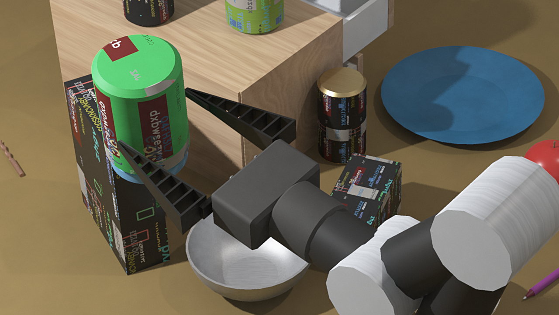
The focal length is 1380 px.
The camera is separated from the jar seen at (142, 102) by 51.5 inches.
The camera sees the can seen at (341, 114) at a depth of 71.6 inches.
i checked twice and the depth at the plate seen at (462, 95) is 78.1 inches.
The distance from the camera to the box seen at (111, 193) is 65.4 inches.
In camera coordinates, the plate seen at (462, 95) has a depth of 78.1 inches.
